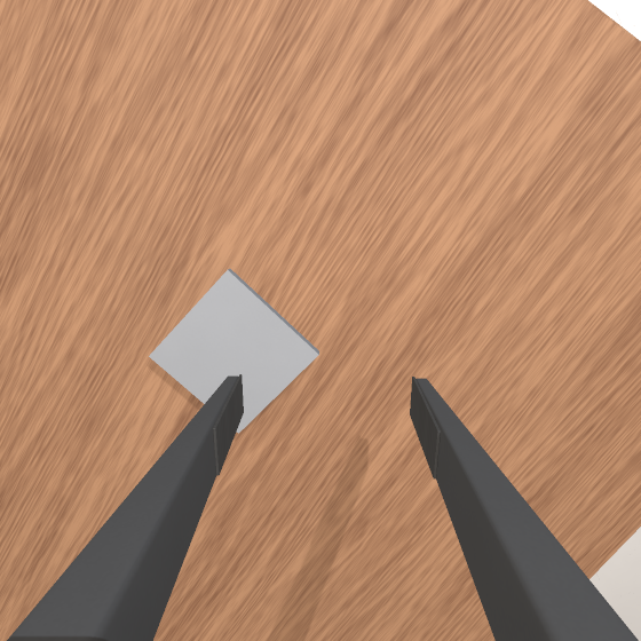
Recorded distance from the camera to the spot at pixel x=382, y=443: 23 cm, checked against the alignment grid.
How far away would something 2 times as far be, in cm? It works out to 46 cm.
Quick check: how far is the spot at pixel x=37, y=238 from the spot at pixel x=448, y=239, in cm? I get 20 cm.
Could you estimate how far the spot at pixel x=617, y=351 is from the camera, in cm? The depth is 22 cm.
